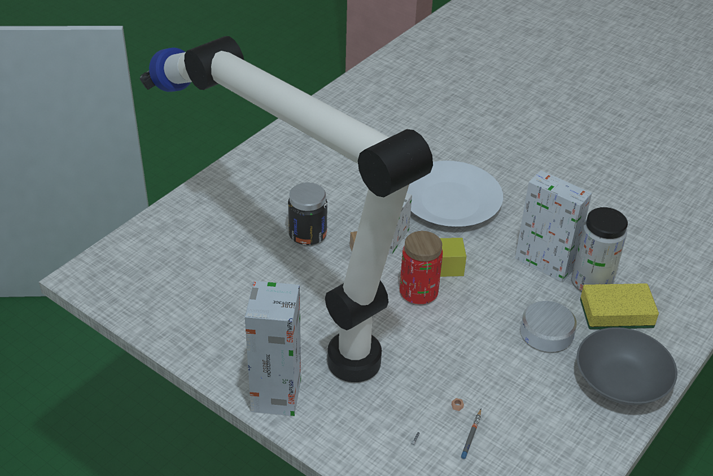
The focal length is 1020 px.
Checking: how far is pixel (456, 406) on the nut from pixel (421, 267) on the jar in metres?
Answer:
0.23 m
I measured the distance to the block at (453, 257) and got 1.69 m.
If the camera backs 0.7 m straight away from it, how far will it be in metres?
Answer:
2.39 m
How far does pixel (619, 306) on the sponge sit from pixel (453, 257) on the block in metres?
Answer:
0.28 m
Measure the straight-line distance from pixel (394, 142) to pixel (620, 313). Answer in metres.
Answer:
0.59 m
